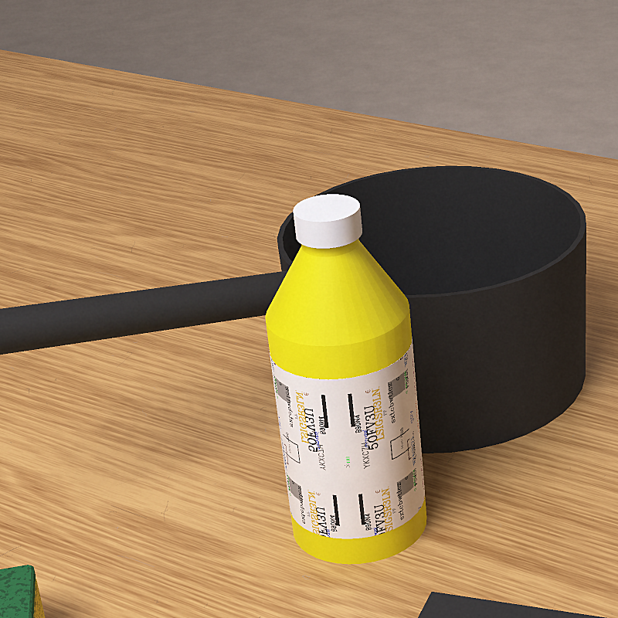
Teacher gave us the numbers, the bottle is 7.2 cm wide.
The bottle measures 7.2 cm across.
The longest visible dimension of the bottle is 19.9 cm.
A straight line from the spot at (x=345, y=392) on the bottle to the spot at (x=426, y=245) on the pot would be 29.1 cm long.
